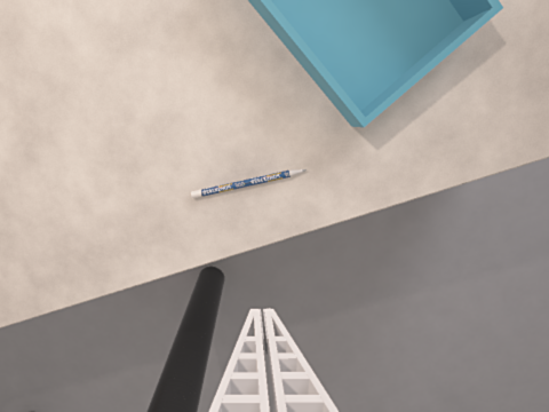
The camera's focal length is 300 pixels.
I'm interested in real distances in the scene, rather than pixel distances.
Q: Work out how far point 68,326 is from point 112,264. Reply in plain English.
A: Roughly 39 inches in a straight line.
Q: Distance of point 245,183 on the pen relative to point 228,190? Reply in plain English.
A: Estimated: 0.8 inches.
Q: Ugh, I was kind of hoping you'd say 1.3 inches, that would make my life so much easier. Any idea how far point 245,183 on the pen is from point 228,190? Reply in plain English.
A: It comes to 0.8 inches.
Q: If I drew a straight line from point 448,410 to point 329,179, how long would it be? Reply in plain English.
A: It comes to 52.4 inches.
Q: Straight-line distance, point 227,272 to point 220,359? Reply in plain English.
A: roughly 14.2 inches
